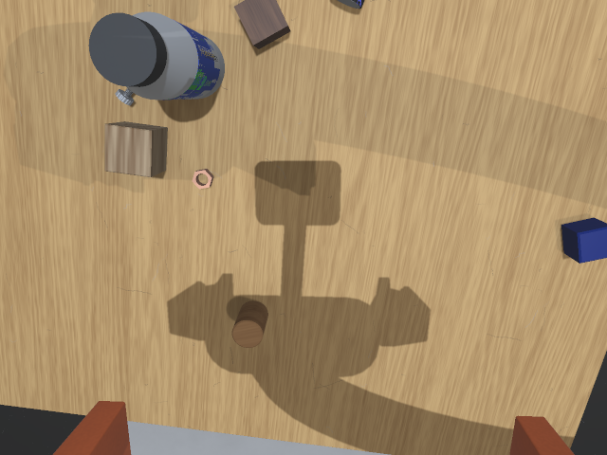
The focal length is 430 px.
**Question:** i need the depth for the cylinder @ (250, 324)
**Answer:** 0.312m.

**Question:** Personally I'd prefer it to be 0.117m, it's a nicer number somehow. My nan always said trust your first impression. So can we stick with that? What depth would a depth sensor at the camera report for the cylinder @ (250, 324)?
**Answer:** 0.312m.

